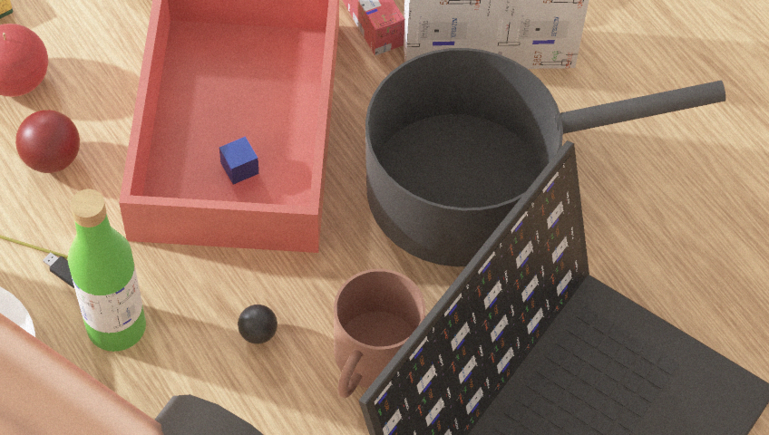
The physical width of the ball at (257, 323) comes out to 0.04 m.
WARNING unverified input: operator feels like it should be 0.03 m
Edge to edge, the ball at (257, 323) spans 0.04 m.
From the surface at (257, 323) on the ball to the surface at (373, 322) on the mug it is 0.12 m.
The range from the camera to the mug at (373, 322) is 1.7 m.
